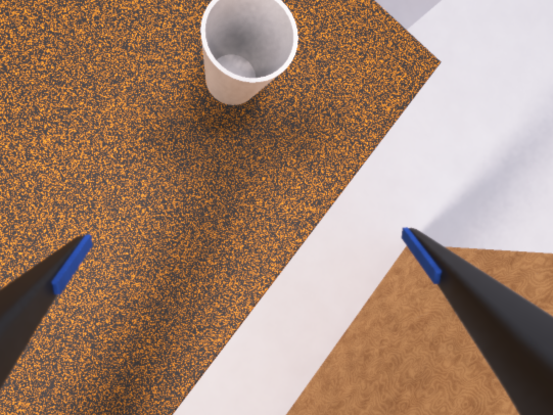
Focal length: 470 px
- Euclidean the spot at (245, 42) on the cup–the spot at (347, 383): 74cm
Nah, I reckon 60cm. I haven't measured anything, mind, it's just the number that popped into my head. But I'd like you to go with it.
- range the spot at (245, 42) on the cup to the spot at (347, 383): 74cm
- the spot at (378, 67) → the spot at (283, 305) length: 69.9cm
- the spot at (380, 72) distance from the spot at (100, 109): 28cm
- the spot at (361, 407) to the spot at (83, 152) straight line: 67.7cm
